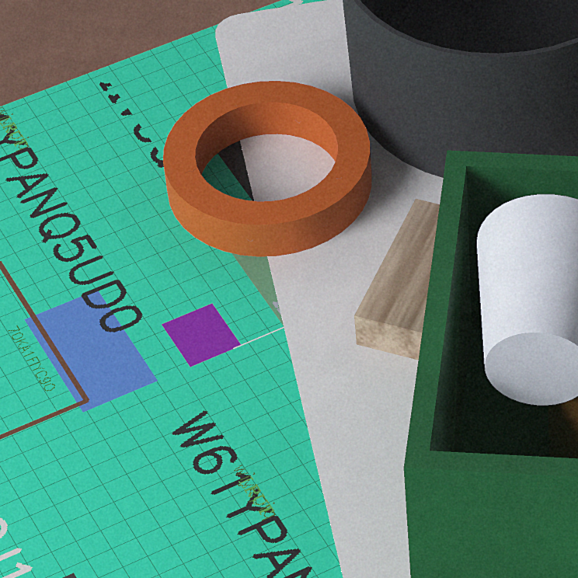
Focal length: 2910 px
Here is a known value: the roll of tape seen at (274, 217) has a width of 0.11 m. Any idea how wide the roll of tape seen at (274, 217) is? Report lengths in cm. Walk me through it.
Real span ≈ 11.0 cm (your figure)
Answer: 11.0 cm
